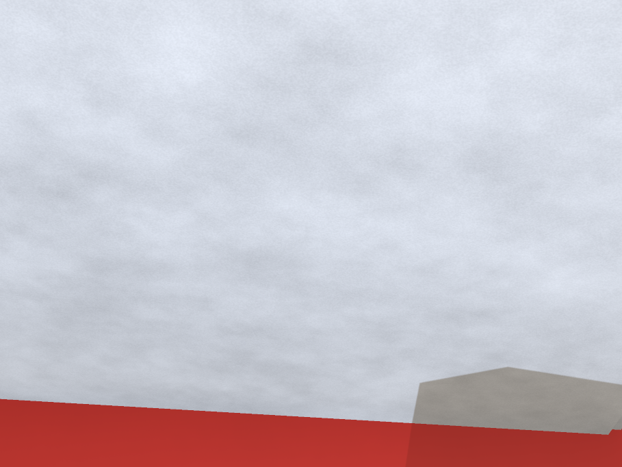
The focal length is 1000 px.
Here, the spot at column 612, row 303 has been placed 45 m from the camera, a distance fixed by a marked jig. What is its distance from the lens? I think there's been a mix-up: it looks like 45 cm, not 45 m.
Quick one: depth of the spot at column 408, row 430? 60 cm.
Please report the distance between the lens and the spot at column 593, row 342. 49 cm.
